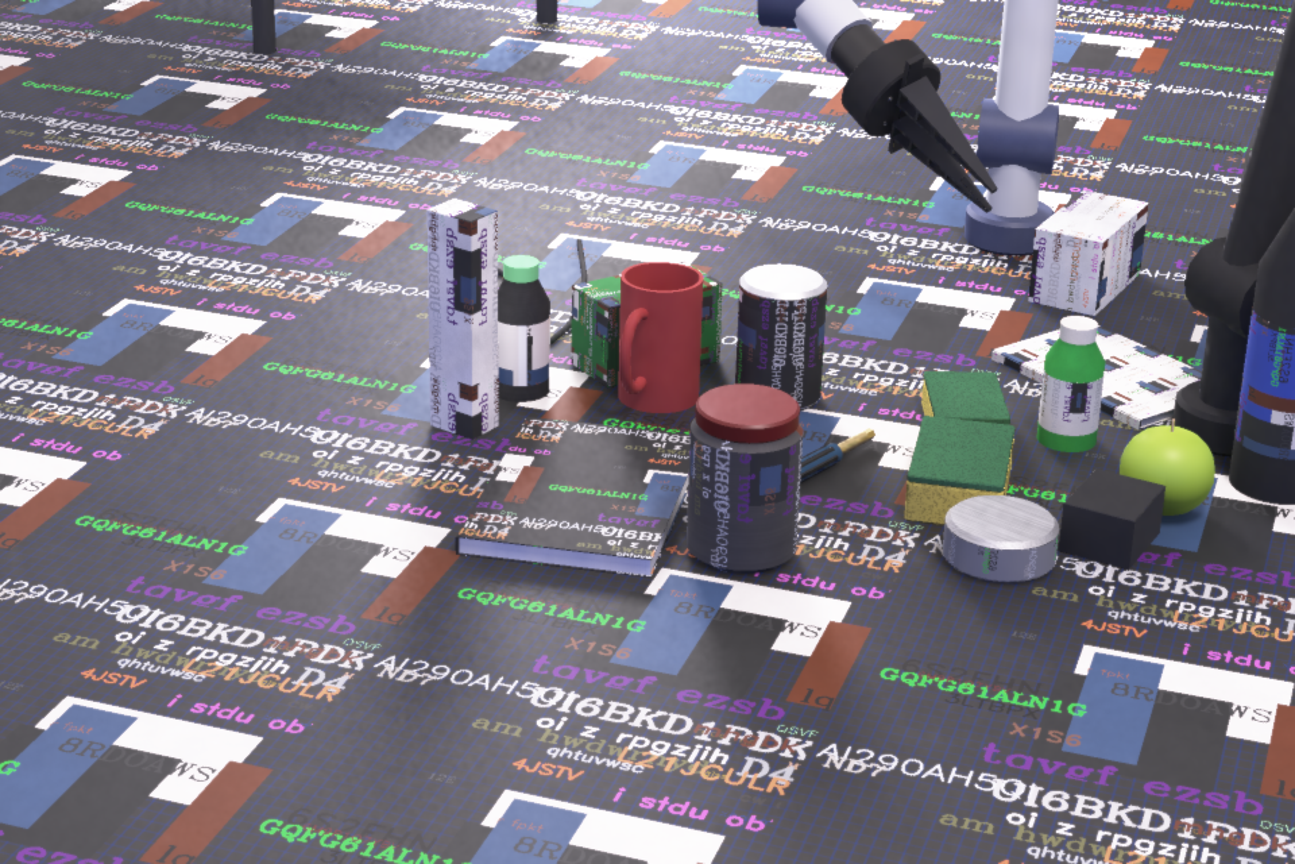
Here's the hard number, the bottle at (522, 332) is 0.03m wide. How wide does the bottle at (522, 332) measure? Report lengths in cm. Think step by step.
Physical size = 3.0 cm (your figure)
Answer: 3.0 cm
